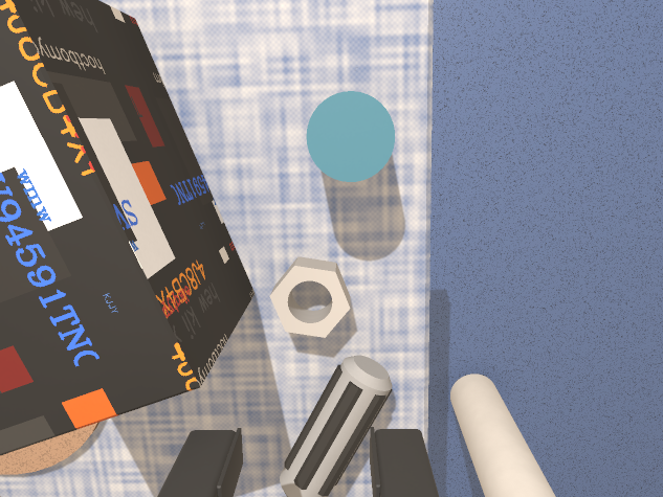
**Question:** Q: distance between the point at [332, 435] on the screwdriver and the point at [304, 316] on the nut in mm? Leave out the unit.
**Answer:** 45

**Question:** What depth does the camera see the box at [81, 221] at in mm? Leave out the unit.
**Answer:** 120

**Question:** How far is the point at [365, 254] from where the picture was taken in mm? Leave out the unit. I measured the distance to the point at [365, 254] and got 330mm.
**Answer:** 330

